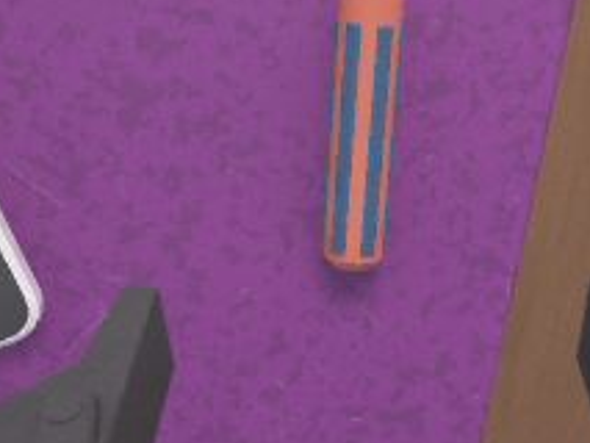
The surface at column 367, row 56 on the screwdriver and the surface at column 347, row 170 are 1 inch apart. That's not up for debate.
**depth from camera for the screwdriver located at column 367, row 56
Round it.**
7 inches

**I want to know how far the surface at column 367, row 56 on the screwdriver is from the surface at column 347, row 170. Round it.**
1 inch

